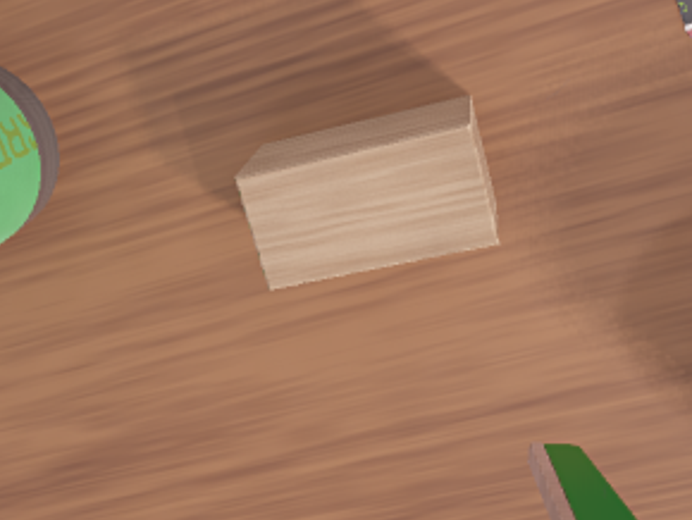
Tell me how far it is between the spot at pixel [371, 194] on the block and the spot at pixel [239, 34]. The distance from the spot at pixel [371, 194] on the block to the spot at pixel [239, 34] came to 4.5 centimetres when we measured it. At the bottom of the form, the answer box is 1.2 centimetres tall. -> 4.5 centimetres
